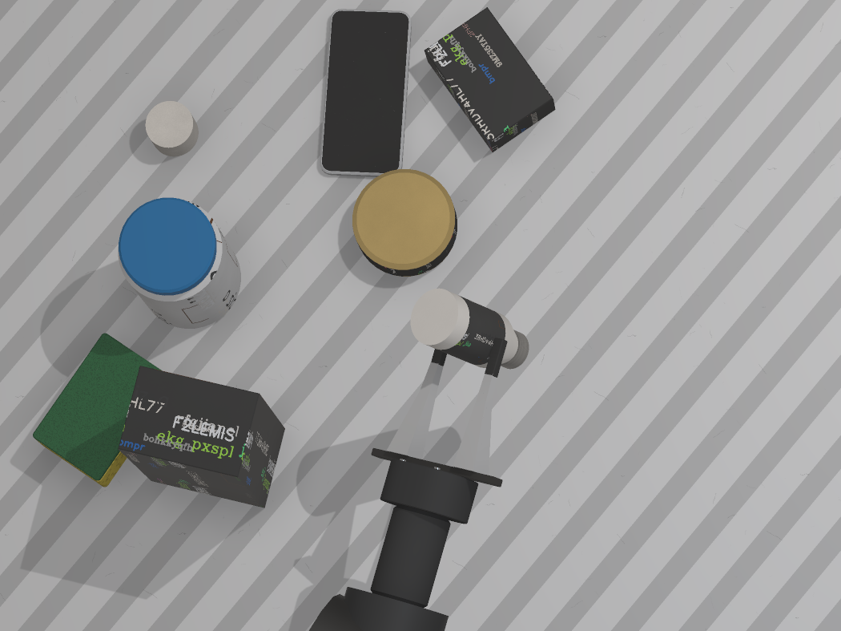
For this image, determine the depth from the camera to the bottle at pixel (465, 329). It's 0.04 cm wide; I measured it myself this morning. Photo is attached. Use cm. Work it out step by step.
0.04 cm can't be right, so I'll go by the picture.
True size: about 4.3 cm
Opposite edges: (459, 358), (481, 305)
Apparent size = sqrt((481 - 459)^2 + (358 - 305)^2) = 57 px
Focal length: about 3570 px
Distance from the camera = focal length * true size / apparent size = 3570 * 4.3 / 57 = 269.3 cm
